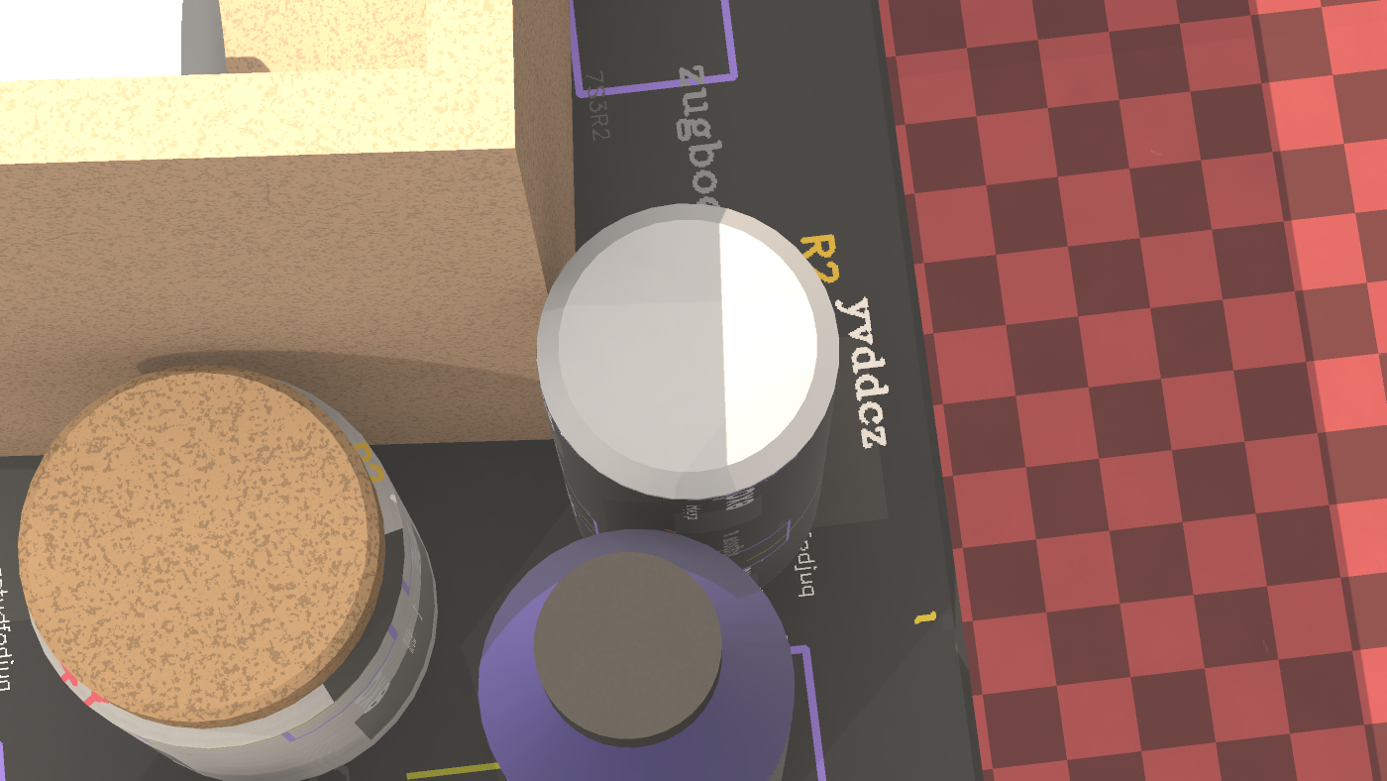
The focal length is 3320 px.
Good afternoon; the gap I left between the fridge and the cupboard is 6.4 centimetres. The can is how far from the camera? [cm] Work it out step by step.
Real size ≈ 5.2 cm
Opposite edges: (537, 365), (831, 411)
Size in the image = √((831 - 537)² + (411 - 365)²) = 298 px
Distance from the camera = focal length × real size / size in the image = 3320 × 5.2 / 298 = 57.9 cm
